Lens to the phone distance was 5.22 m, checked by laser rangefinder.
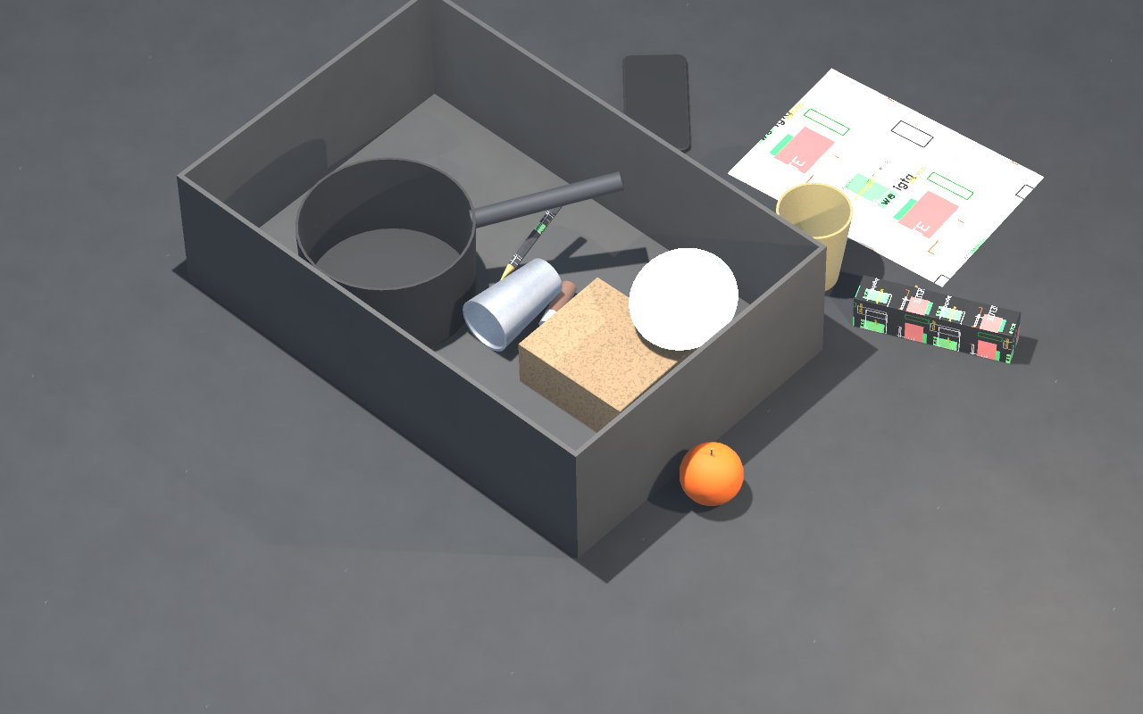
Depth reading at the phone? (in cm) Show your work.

Distance ≈ 522.0 cm, as given
No estimate is needed, so the answer is 522.0 cm.
